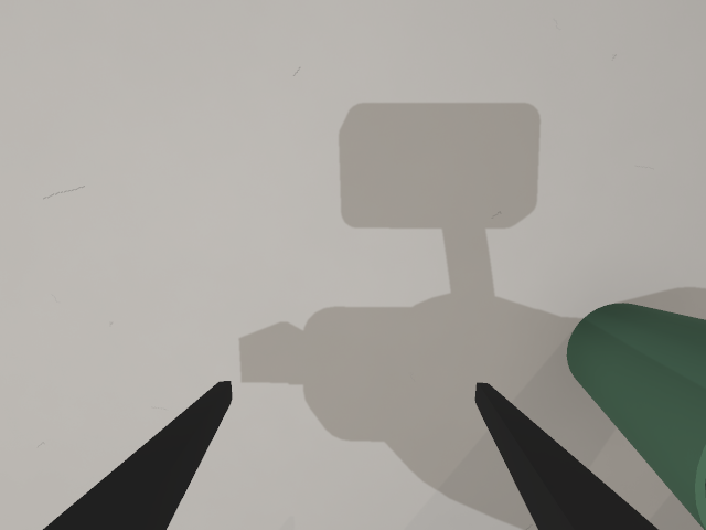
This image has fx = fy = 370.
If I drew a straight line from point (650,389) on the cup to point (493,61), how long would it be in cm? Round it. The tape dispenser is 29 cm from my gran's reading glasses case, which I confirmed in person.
approx. 15 cm
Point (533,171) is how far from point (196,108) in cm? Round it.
approx. 17 cm
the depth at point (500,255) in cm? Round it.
approx. 19 cm
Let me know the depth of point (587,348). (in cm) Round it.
approx. 18 cm
